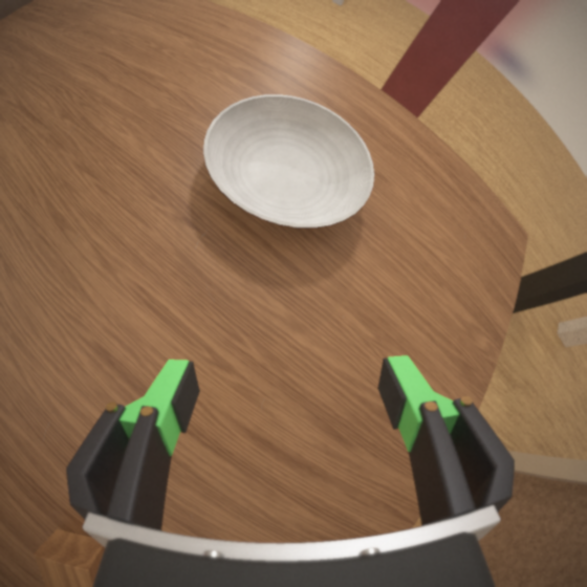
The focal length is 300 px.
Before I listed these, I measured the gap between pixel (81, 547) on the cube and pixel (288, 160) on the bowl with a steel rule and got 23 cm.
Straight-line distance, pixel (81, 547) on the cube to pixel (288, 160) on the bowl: 23 cm.
